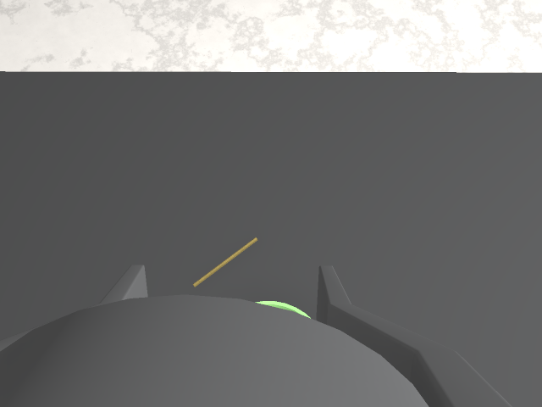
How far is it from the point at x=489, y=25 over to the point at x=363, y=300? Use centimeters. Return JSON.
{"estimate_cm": 157.8}
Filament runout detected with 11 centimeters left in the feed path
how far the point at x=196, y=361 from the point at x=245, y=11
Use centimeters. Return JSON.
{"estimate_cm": 170.2}
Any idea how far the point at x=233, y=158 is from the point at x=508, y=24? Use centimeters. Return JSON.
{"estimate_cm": 159.4}
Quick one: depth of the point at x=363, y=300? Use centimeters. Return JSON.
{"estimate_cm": 40.3}
